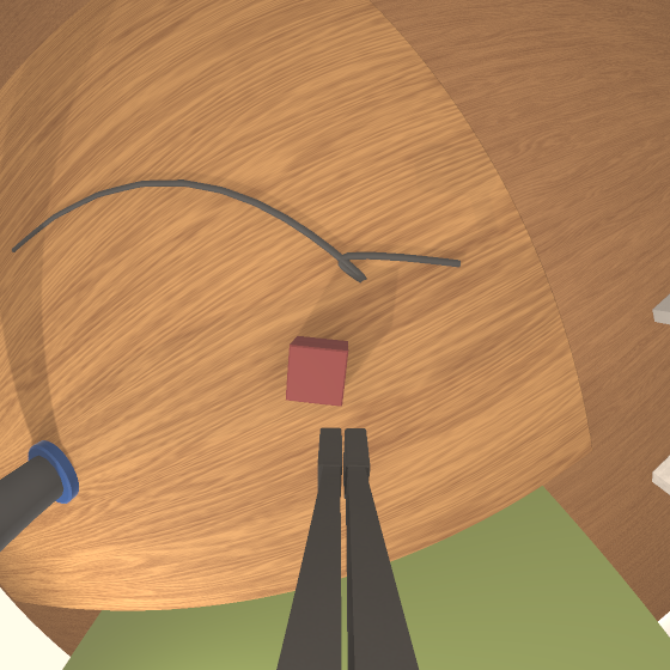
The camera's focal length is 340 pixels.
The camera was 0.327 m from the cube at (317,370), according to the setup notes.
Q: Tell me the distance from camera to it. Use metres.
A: 0.327
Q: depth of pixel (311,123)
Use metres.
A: 0.341
